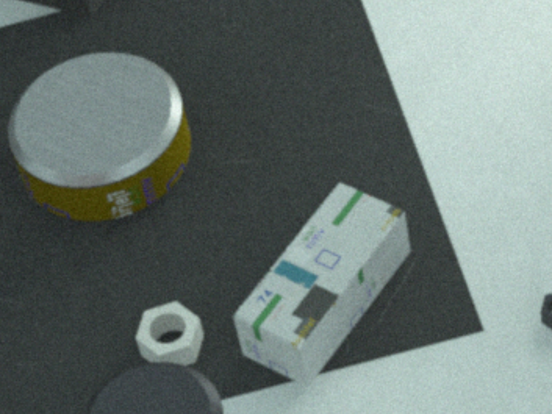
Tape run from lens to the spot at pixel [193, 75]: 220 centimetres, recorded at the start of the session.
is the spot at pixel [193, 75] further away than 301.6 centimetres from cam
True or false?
false
